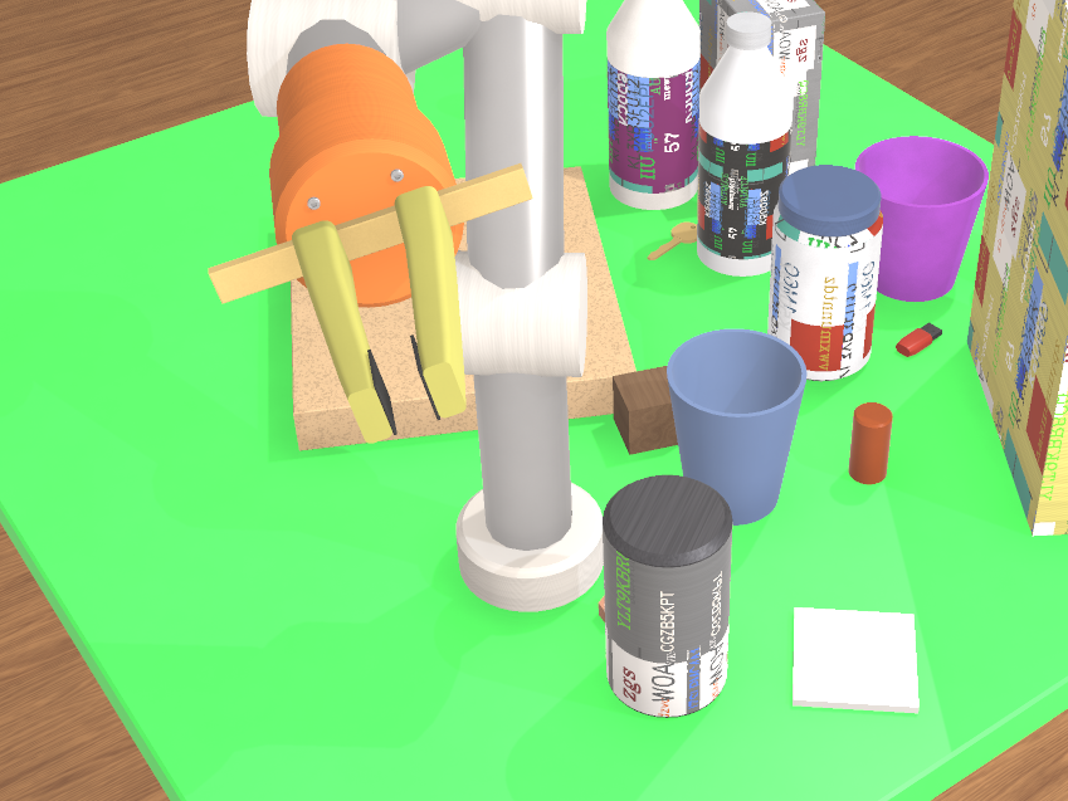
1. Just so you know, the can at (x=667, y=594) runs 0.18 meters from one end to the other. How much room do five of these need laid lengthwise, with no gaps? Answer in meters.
0.9m.
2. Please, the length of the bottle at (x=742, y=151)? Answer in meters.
0.262m.
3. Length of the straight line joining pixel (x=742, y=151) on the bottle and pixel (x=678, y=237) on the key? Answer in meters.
0.163m.
